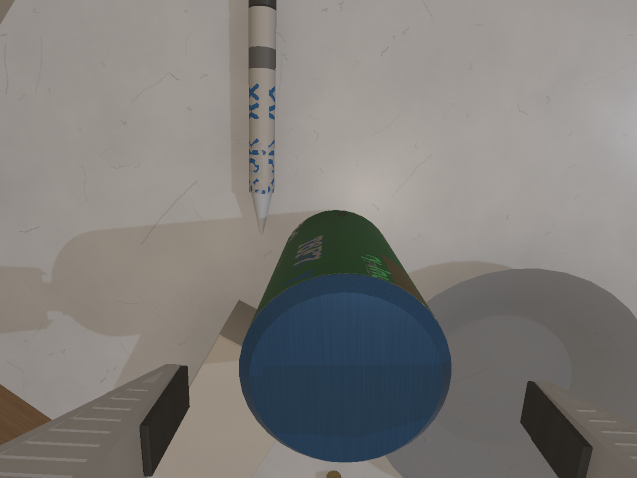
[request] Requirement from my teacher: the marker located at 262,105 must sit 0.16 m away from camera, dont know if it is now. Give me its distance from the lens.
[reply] 0.196 m
